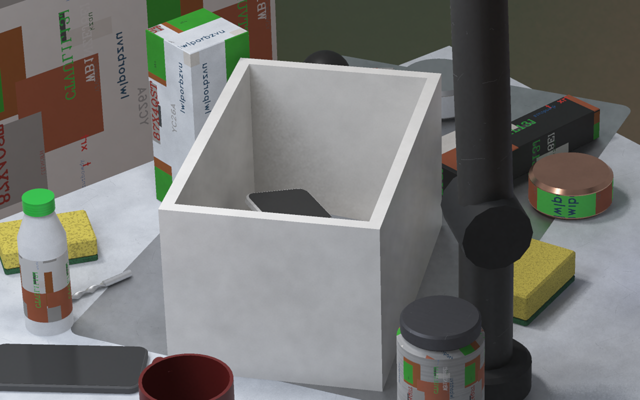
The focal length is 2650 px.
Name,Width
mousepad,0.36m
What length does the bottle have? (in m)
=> Around 0.14m long.
